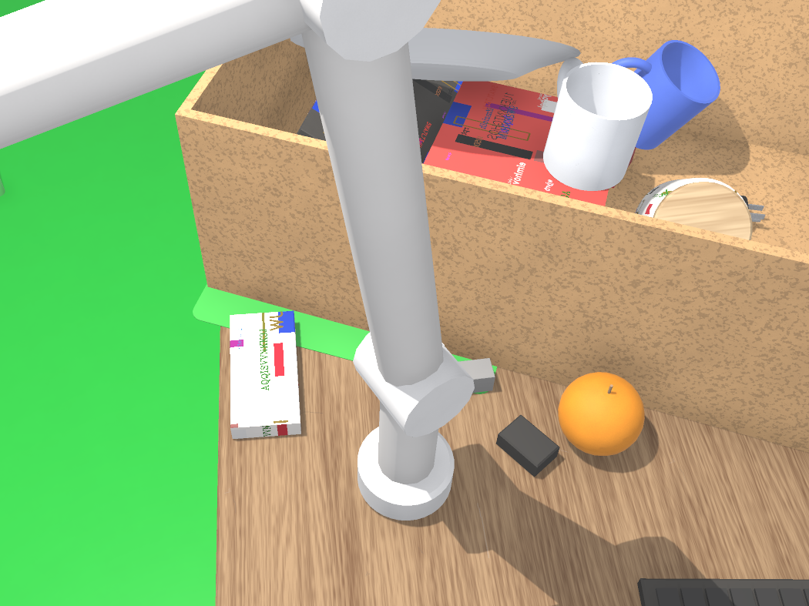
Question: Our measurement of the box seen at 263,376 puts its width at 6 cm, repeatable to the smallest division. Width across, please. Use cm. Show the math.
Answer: Physical size = 6.0 cm, as given
No estimate is needed, so the answer is 6.0 cm.
